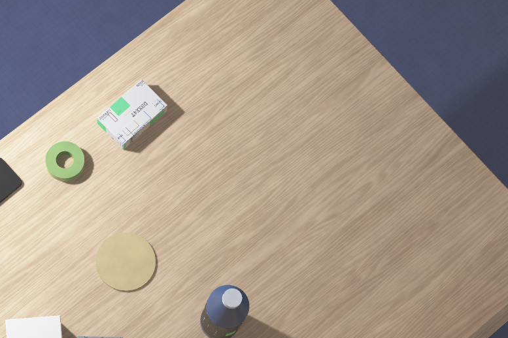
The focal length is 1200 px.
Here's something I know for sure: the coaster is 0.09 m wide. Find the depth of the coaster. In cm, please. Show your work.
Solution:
Actual size = 9.0 cm (given)
Endpoints: (95, 261), (155, 261)
Apparent size = 155 - 95 = 60 px
Depth = focal length × actual size / apparent size = 1200 × 9.0 / 60 = 180.0 cm
